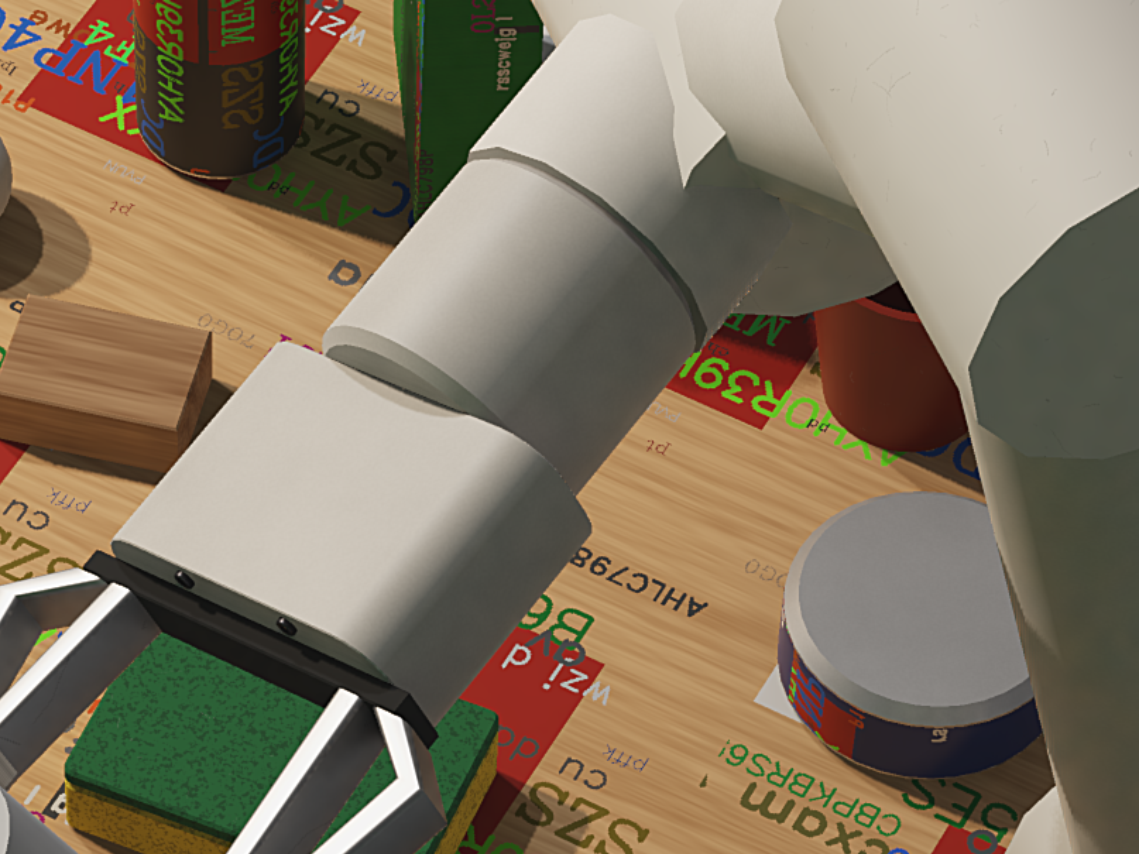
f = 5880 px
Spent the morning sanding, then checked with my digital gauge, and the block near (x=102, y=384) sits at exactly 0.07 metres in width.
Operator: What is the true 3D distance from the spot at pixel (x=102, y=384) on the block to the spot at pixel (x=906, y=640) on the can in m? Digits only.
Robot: 0.29
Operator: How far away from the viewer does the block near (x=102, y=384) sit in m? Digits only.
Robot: 2.03
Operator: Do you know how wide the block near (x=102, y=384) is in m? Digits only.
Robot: 0.07
